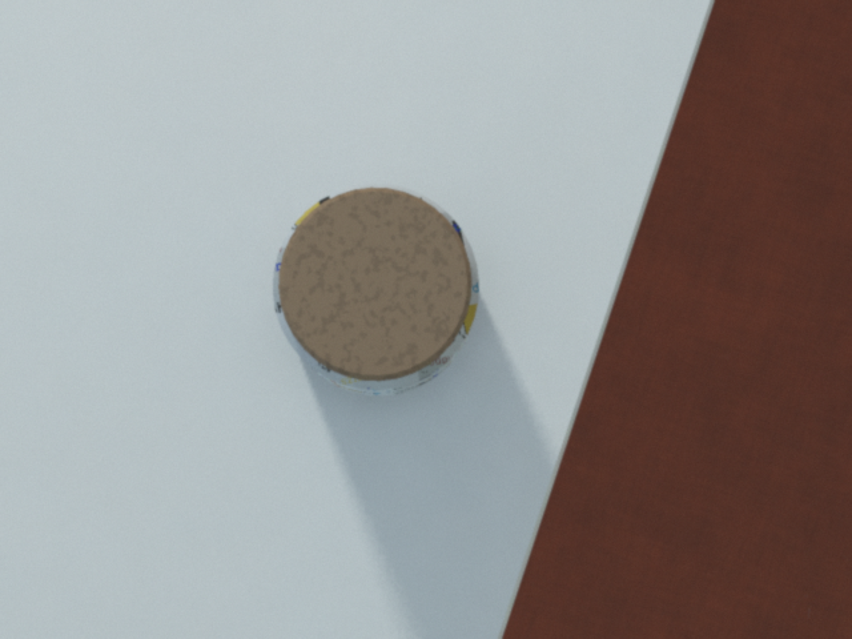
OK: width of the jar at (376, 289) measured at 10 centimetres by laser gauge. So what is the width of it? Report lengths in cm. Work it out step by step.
True span ≈ 10.0 cm (as stated)
Answer: 10.0 cm
